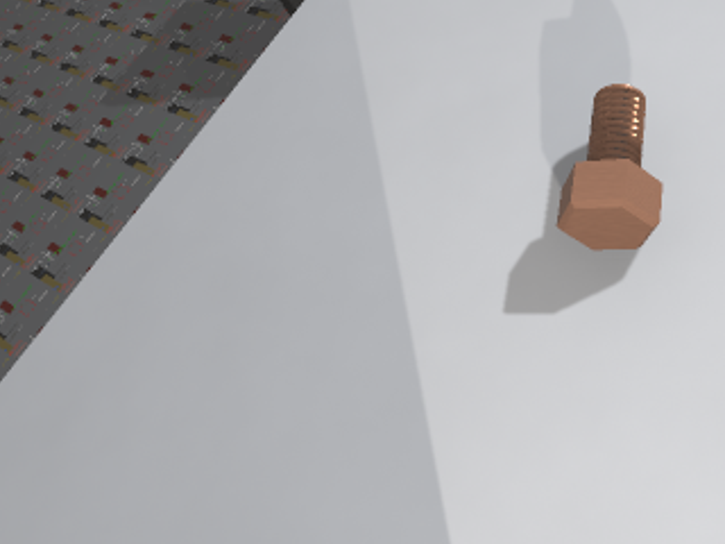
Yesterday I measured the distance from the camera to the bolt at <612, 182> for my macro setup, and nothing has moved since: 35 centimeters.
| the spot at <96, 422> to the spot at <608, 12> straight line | 35 centimeters |
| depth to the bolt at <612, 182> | 35 centimeters |
